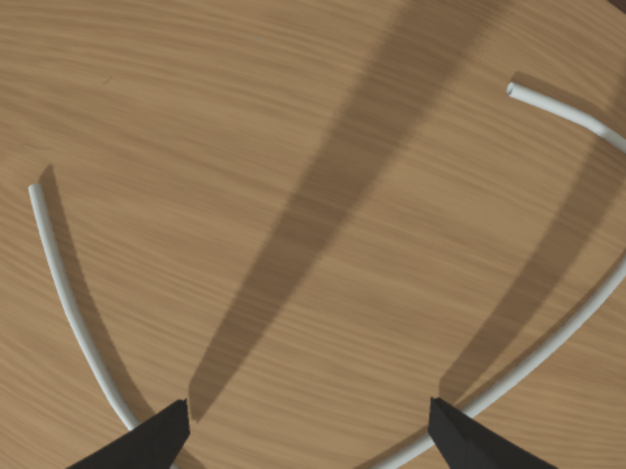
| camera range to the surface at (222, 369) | 0.132 metres |
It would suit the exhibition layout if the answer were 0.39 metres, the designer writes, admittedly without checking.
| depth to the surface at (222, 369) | 0.132 metres |
